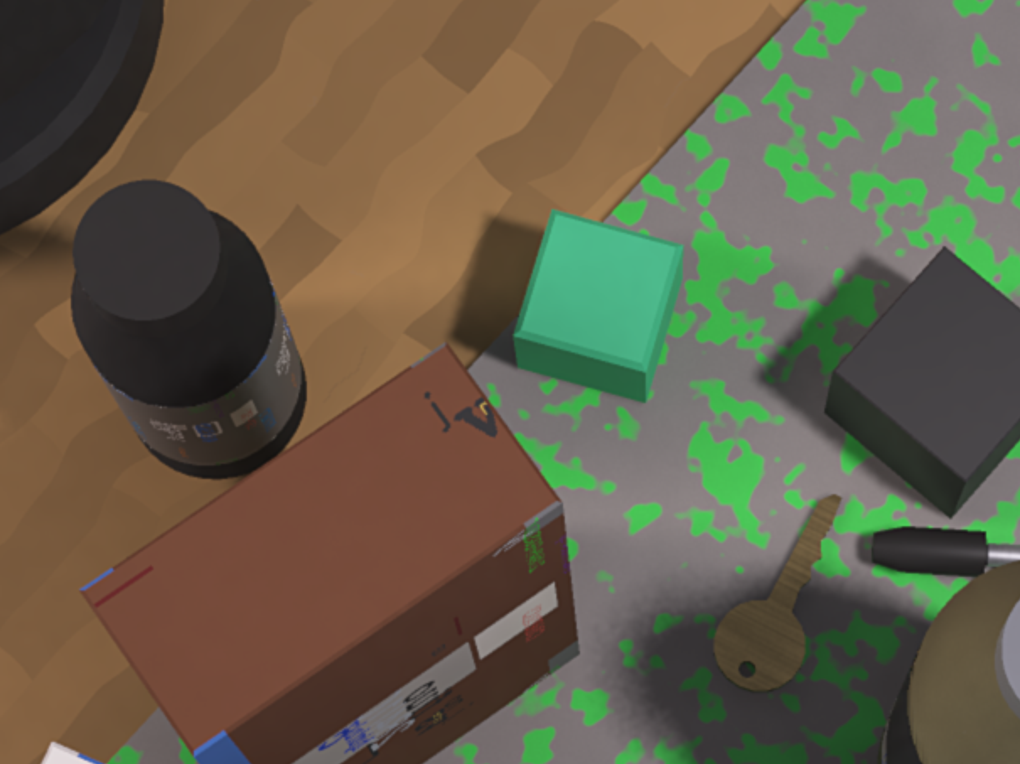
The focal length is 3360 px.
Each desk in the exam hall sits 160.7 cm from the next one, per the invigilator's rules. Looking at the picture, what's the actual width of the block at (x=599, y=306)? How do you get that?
Depth ≈ 77.0 cm
Opposite edges: (529, 286), (668, 325)
Size in pixels = √((668 − 529)² + (325 − 286)²) = 144 px
True size = depth × size in pixels / focal length = 77.0 × 144 / 3360 = 3.3 cm
